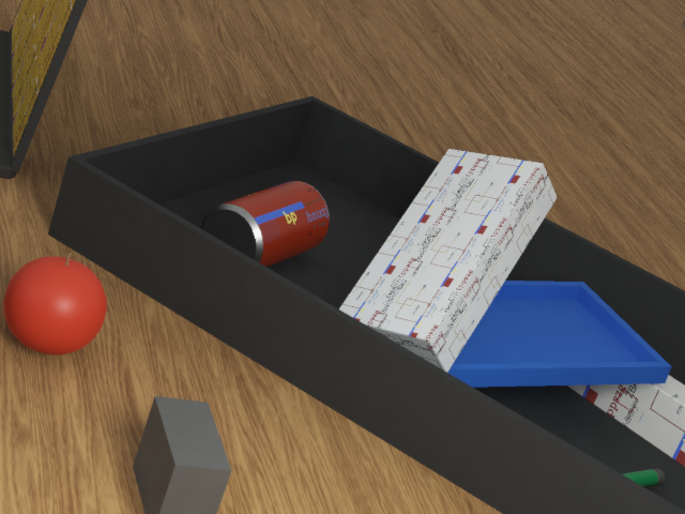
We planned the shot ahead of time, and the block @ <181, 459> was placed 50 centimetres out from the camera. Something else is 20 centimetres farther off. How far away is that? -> 70 centimetres
